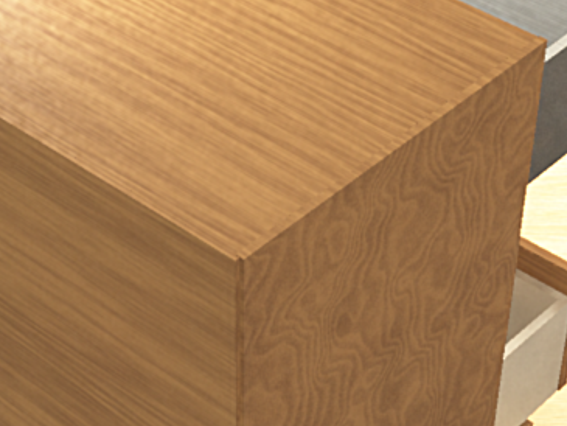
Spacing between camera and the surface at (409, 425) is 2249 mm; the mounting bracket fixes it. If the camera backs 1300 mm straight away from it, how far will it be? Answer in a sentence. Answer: That would be 3549 mm.
